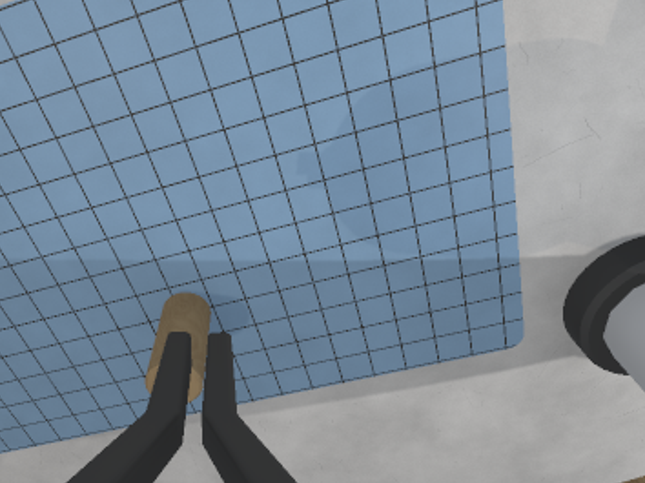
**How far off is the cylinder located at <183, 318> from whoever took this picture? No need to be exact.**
0.26m

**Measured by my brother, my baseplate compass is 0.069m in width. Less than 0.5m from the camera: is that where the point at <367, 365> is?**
Yes

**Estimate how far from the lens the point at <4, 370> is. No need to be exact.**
0.3m

